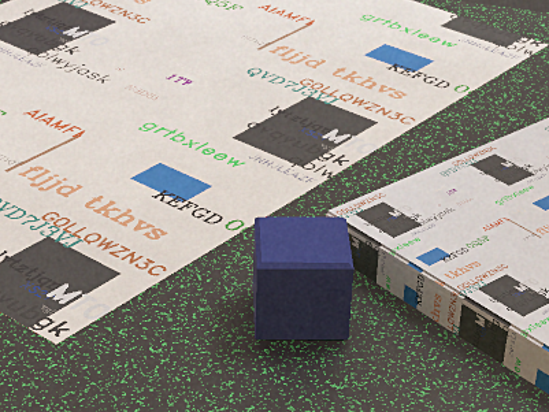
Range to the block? It's 41 centimetres away.
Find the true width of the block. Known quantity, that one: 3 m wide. That 3 m doesn't fit this picture. I'd estimate 3 centimetres.
